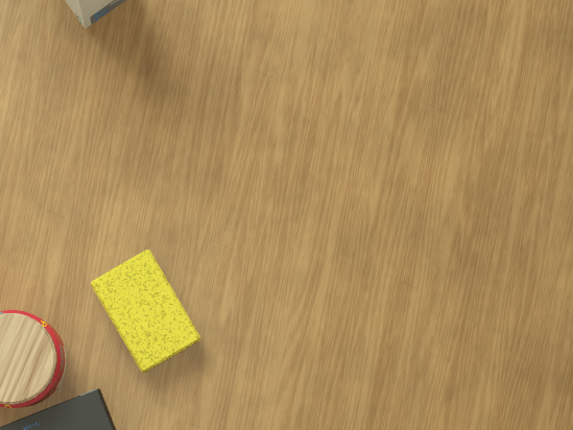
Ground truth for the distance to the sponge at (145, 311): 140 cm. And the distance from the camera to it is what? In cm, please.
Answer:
140 centimeters
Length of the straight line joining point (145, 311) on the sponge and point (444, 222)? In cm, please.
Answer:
28 centimeters
